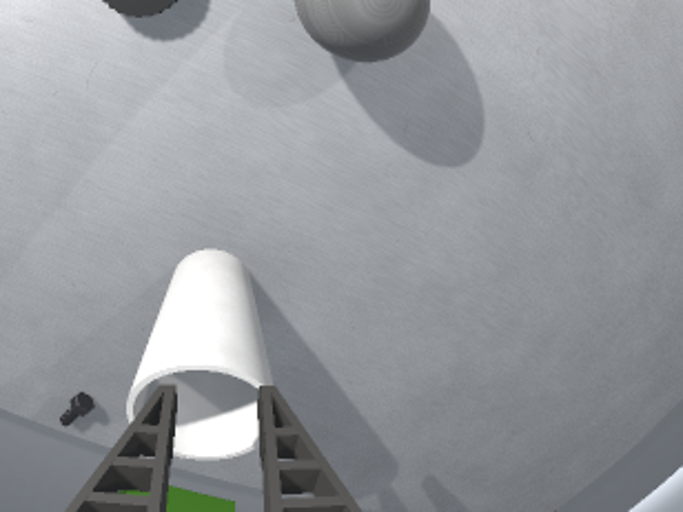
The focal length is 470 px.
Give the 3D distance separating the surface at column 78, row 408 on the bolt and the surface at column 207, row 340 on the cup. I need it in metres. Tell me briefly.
roughly 0.183 meters
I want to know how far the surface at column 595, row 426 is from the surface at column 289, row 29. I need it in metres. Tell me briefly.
Straight line: 0.496 meters.
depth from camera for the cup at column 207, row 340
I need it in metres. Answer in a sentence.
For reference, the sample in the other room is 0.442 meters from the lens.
I'd estimate 0.179 meters.
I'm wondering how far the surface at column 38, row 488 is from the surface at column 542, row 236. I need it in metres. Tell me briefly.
Looks like 2.423 meters.
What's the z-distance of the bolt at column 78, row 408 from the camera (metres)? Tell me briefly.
Around 0.282 meters.
